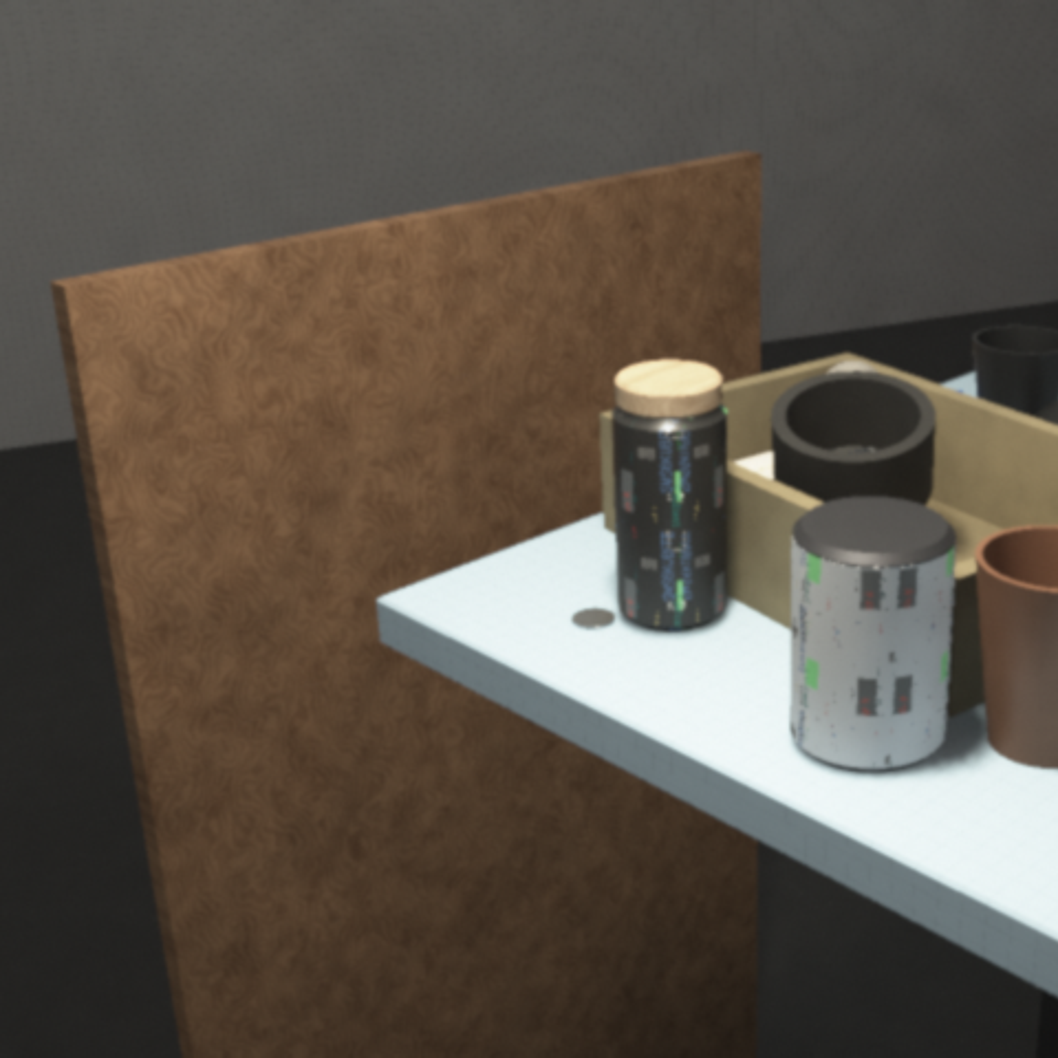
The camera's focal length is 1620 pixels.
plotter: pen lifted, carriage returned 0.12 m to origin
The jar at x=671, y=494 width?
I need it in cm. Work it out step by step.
Distance ≈ 84.7 cm
Edge pixels: (616, 497), (726, 497)
Size in pixels = 726 - 616 = 110 px
True size = distance * size in pixels / focal length = 84.7 * 110 / 1620 = 5.8 cm
